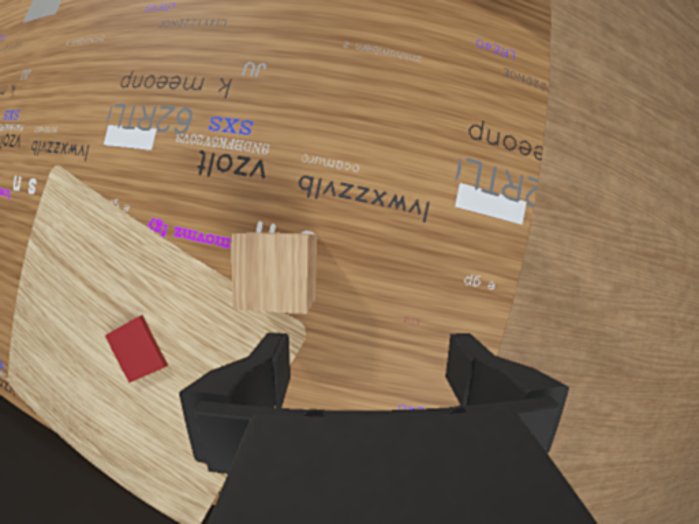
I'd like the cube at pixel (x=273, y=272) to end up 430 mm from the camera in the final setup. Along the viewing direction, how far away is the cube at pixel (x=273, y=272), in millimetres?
219
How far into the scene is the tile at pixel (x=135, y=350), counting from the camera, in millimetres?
272
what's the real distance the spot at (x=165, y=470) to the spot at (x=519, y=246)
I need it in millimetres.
402
